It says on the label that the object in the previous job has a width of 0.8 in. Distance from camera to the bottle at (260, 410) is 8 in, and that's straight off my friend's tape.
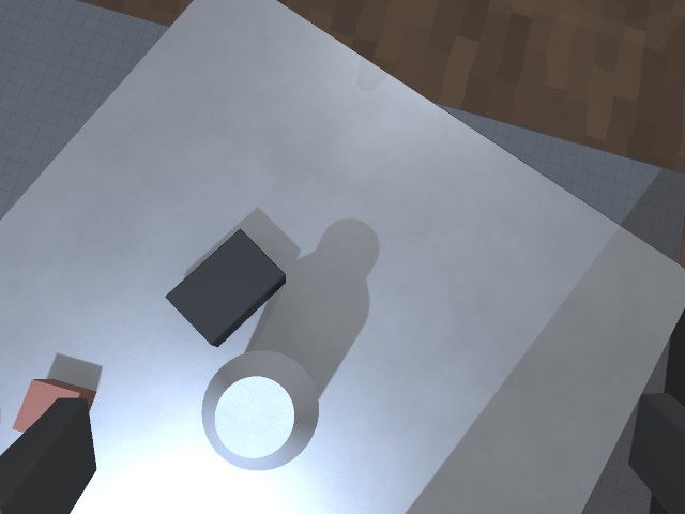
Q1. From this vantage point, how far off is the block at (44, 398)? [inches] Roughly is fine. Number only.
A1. 12

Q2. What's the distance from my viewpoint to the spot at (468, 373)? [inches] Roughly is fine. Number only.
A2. 14

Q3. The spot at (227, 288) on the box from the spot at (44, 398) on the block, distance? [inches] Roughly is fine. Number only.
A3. 5

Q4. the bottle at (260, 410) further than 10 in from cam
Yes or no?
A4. No

